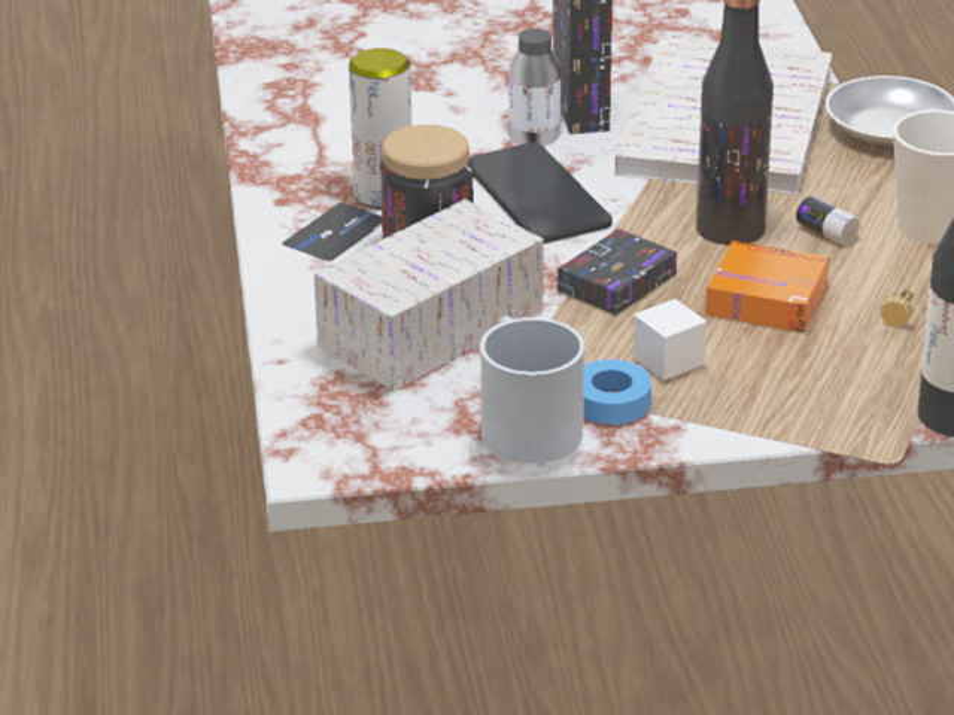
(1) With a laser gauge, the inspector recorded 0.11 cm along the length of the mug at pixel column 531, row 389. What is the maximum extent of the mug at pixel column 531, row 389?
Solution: That 0.11 cm doesn't fit this picture. I'd estimate 0.11 m.
